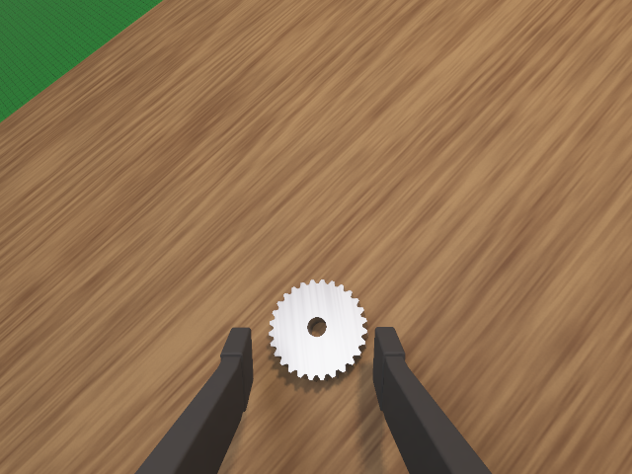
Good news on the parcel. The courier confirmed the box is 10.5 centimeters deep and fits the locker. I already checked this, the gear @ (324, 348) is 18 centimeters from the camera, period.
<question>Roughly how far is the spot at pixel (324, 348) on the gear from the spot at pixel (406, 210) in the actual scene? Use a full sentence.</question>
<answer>Measured in 3D, the distance from the spot at pixel (324, 348) on the gear to the spot at pixel (406, 210) is 9.3 centimeters.</answer>
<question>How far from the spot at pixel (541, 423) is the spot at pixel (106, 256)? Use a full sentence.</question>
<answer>The vector from the spot at pixel (106, 256) to the spot at pixel (541, 423) has a length of 26.1 centimeters.</answer>
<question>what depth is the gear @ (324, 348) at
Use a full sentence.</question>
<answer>Seen from the camera, the gear @ (324, 348) lies at a depth of 18 centimeters.</answer>
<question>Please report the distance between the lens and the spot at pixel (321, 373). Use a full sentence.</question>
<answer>The camera depth at the spot at pixel (321, 373) is 17.5 centimeters.</answer>
